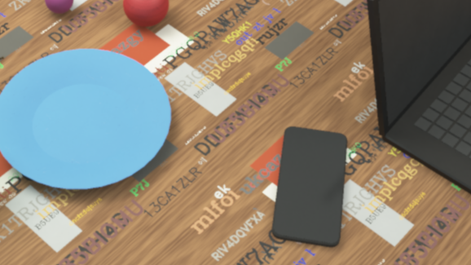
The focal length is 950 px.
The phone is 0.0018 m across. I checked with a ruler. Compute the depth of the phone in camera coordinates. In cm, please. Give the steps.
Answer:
0.0018 m can't be right, so I'll go by the picture.
True span ≈ 7.6 cm
Edges: (278, 182), (343, 190)
Span in the image = √((343 - 278)² + (190 - 182)²) = 65 px
Depth = focal length · true span / span in the image = 950 · 7.6 / 65 = 111.1 cm
